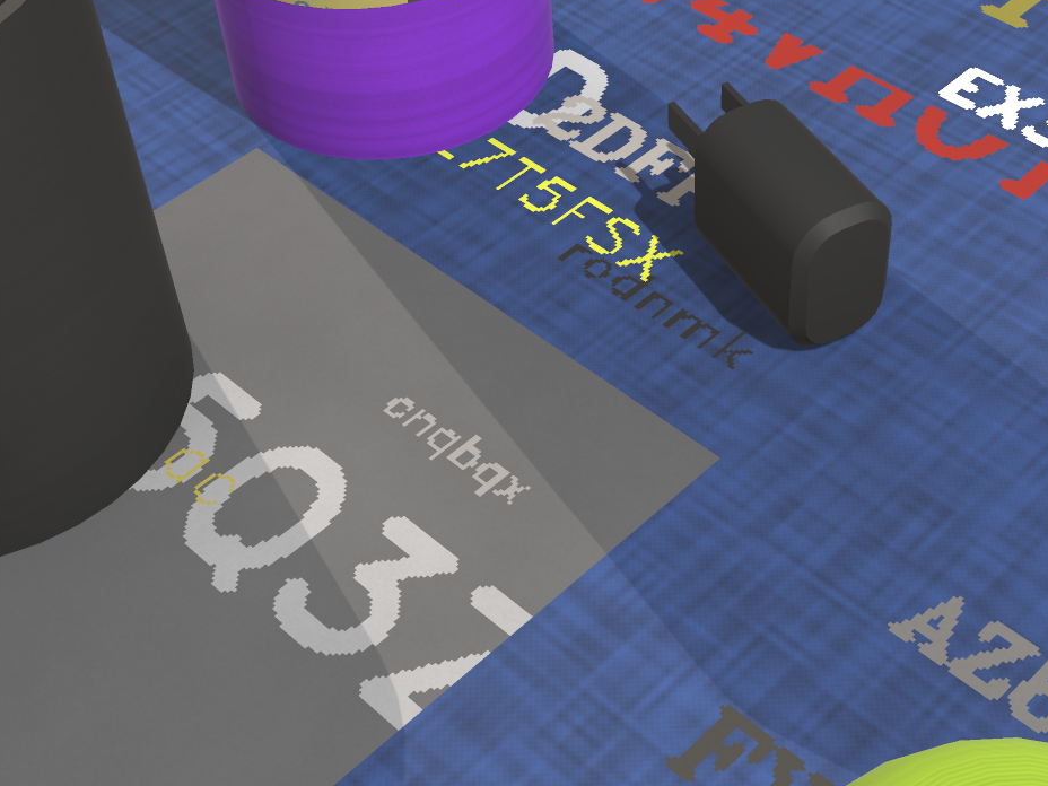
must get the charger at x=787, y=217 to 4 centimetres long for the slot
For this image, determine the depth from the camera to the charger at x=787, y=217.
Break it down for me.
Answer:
Real size ≈ 4.9 cm
Edge pixels: (710, 125), (874, 313)
Size in the image = √((874 - 710)² + (313 - 125)²) = 249 px
Focal length ≈ 1800 px
Depth = focal length · real size / size in the image = 1800 · 4.9 / 249 = 35.4 cm
